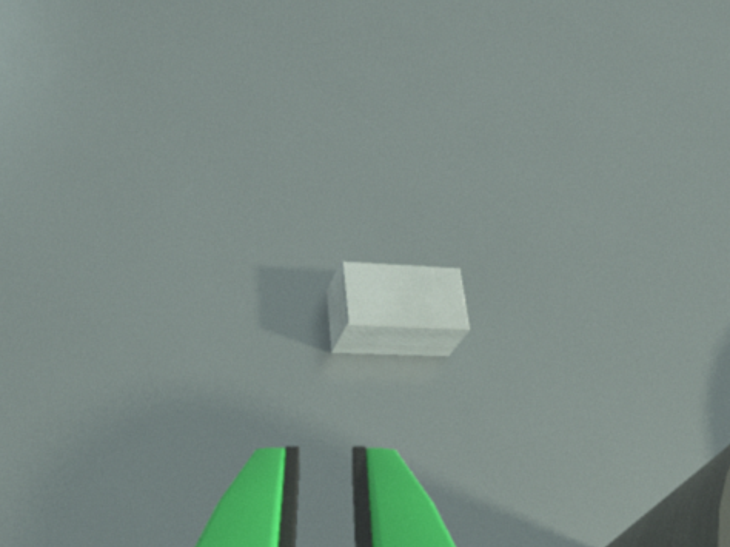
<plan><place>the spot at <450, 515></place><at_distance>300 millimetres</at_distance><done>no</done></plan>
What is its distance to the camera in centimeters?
28 cm
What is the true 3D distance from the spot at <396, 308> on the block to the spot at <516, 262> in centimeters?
7 cm
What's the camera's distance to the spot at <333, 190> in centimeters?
33.1 cm
